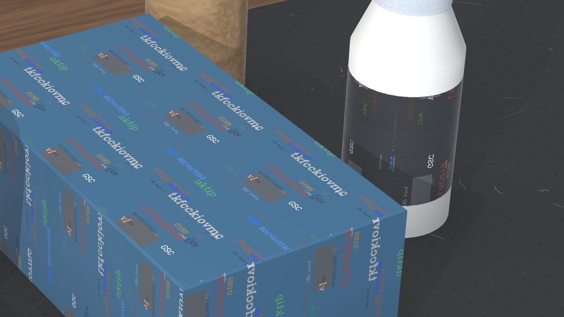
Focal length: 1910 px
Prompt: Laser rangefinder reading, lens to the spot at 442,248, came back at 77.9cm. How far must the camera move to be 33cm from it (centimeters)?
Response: 44.9cm

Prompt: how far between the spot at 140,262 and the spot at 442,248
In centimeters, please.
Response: About 16.5cm

